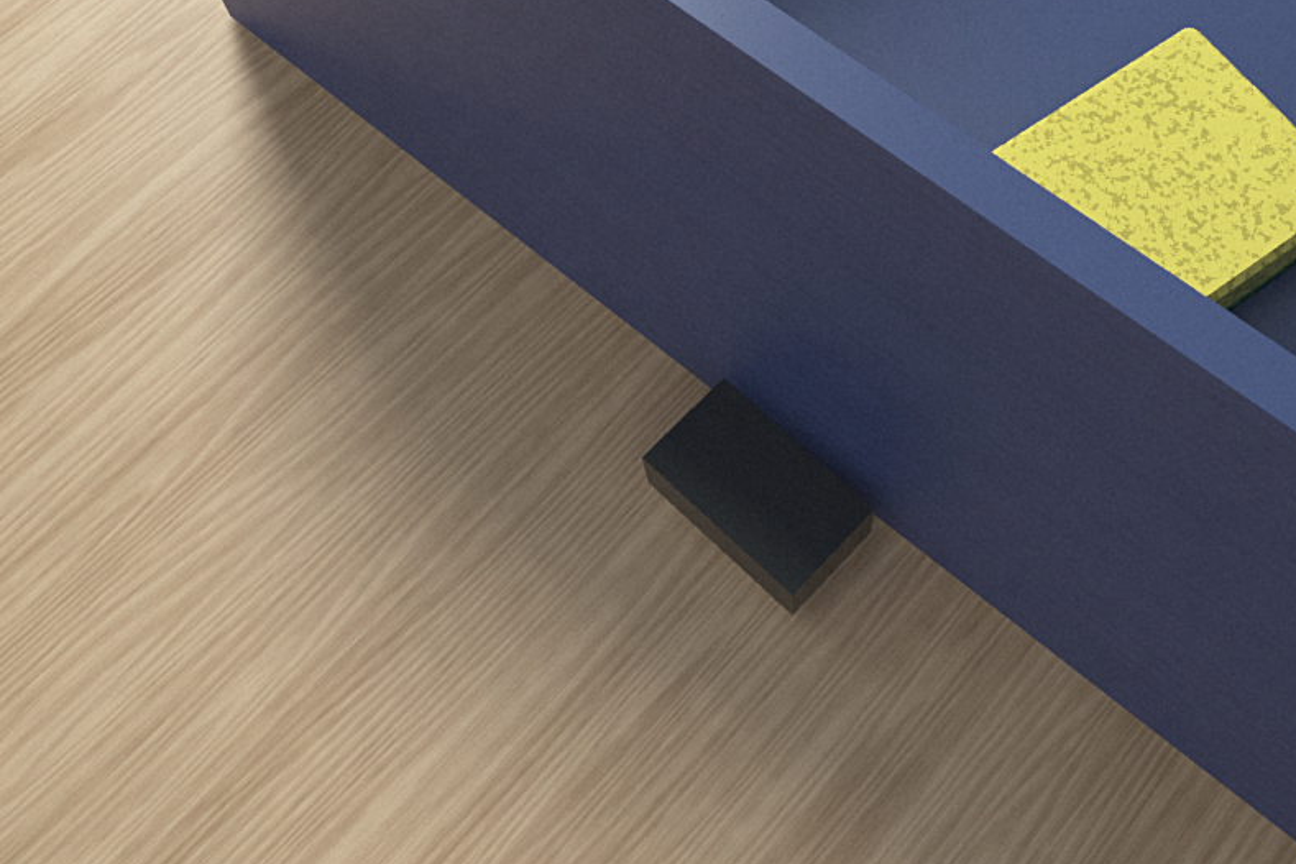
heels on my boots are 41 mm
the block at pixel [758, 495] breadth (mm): 32
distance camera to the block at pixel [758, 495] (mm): 375
